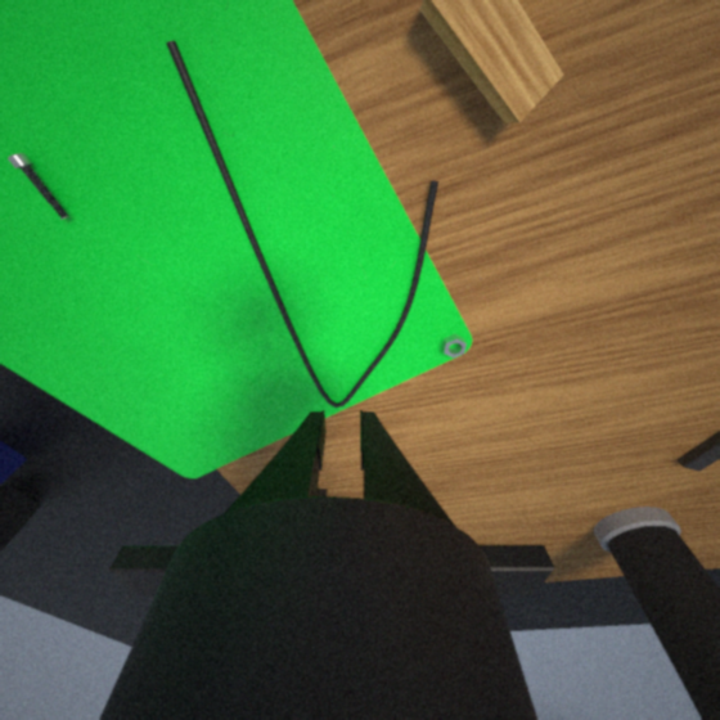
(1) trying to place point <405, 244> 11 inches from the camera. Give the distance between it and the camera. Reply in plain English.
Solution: I'd estimate 8.6 inches.
